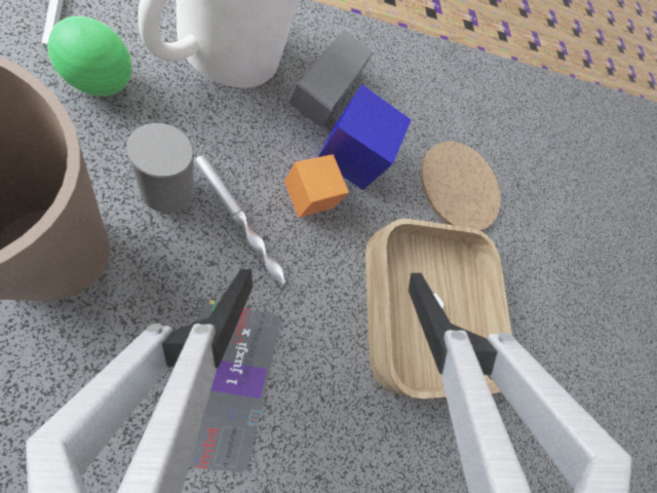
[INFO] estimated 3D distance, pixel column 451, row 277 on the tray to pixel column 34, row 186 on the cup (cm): 26.8
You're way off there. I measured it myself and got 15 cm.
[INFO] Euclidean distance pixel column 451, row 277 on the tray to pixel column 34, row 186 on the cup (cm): 15
